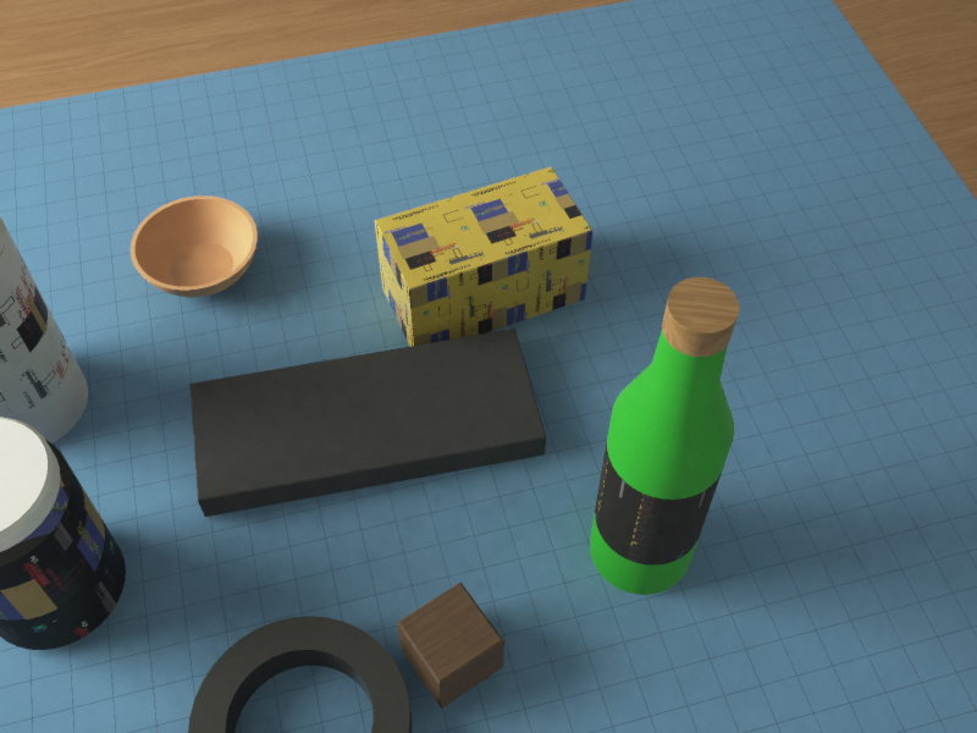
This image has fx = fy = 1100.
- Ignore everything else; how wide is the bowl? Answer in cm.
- Approx. 8.3 centimeters.
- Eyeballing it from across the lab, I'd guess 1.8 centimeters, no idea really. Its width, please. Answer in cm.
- Approx. 8.3 centimeters.
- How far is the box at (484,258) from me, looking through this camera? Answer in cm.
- Approx. 68.7 centimeters.
